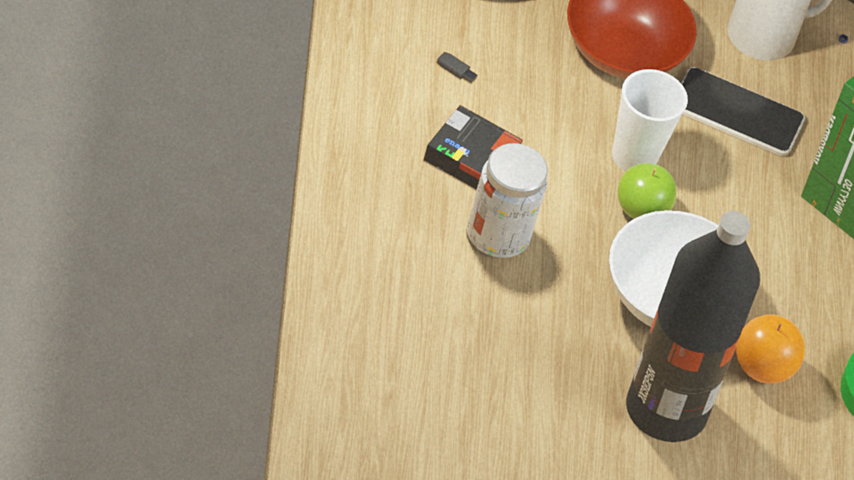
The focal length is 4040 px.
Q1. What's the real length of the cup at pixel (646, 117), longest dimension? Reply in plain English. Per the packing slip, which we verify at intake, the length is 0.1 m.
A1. Along its longest axis, the cup at pixel (646, 117) measures 0.1 m.

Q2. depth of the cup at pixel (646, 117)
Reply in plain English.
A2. Seen from the camera, the cup at pixel (646, 117) lies at a depth of 4.28 m.

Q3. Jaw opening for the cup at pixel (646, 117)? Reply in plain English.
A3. The span of the cup at pixel (646, 117) from edge to edge is 0.06 m.

